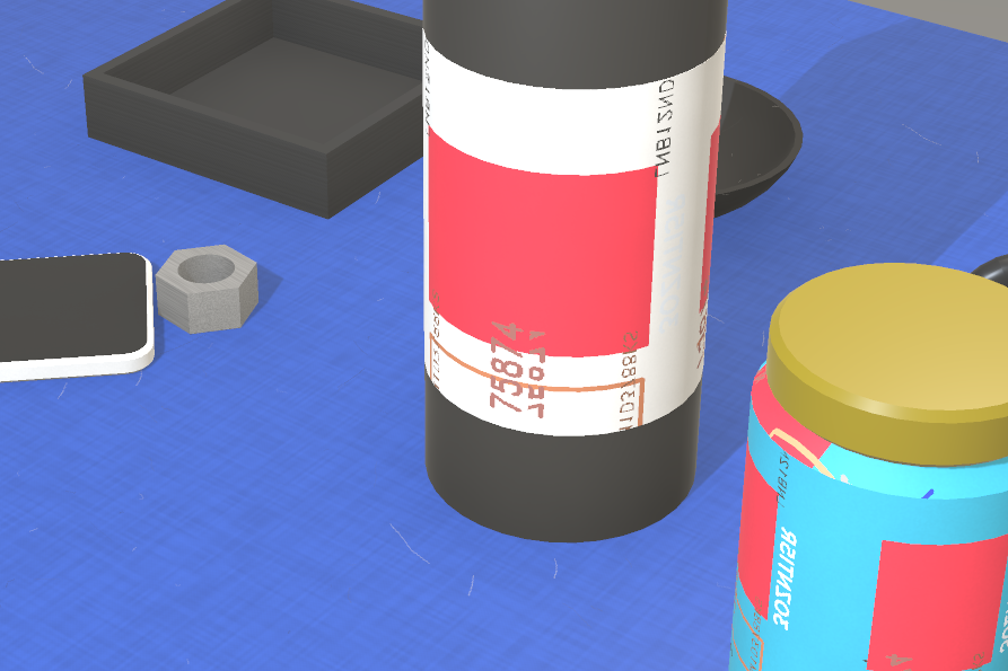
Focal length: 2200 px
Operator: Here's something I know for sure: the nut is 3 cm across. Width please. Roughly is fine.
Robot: 3 cm
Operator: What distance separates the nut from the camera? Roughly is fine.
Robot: roughly 66 cm
